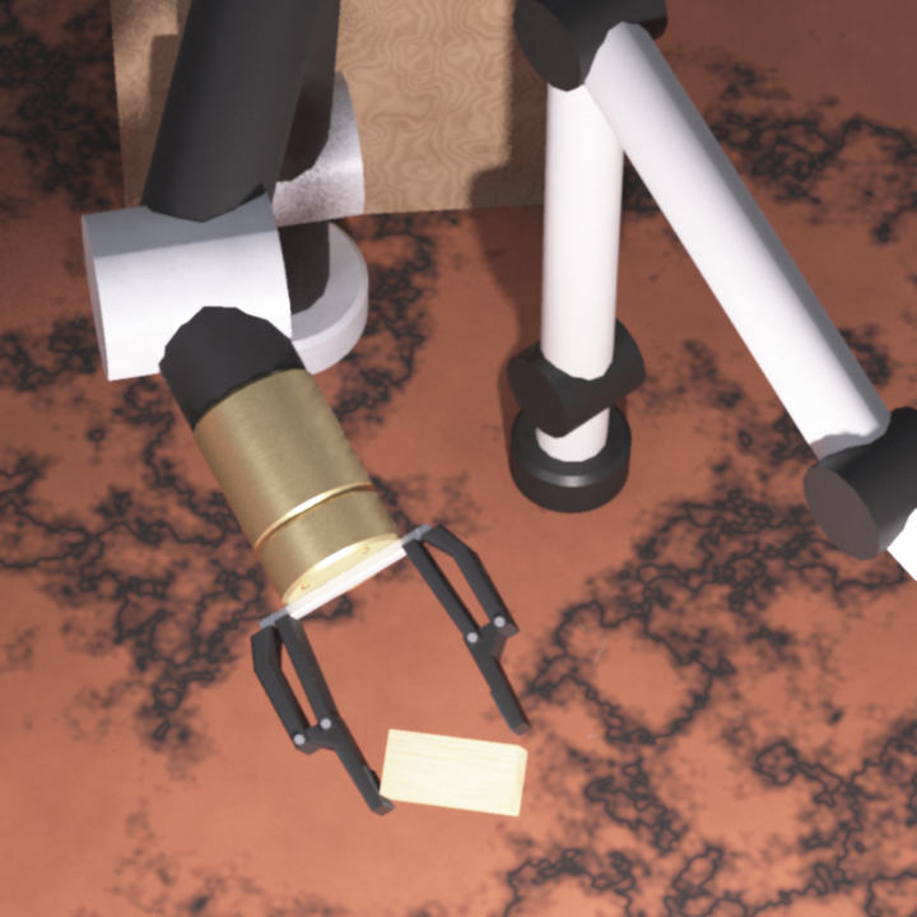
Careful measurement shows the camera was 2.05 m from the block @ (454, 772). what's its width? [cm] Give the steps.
Distance = 205.0 cm, as given
Edge pixels: (449, 806), (458, 738)
Span in pixels = √((458 − 449)² + (806 − 738)²) = 69 px
Focal length ≈ 3910 px
Real span = distance × span in pixels / focal length = 205.0 × 69 / 3910 = 3.6 cm
